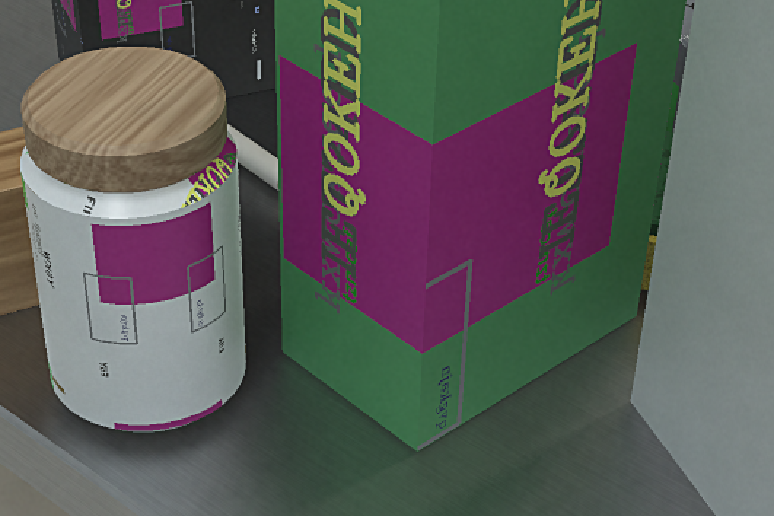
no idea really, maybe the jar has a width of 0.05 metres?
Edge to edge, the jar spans 0.06 metres.
